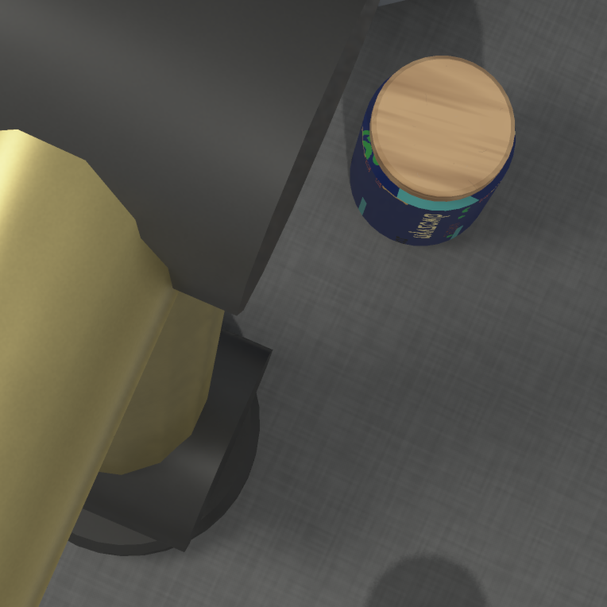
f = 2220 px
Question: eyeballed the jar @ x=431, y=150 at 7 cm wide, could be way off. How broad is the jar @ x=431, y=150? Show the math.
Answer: Distance ≈ 94.6 cm
Edges: (365, 111), (495, 188)
Size in pixels = √((495 - 365)² + (188 - 111)²) = 151 px
Physical size = distance × size in pixels / focal length = 94.6 × 151 / 2220 = 6.4 cm
